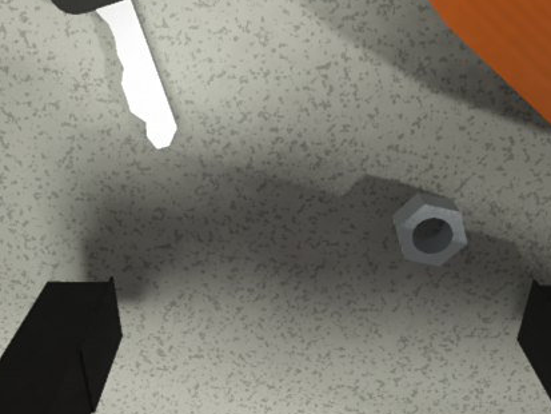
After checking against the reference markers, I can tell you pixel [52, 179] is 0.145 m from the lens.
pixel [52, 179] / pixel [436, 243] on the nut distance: 0.103 m.
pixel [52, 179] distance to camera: 0.145 m.
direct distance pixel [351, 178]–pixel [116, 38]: 0.067 m.
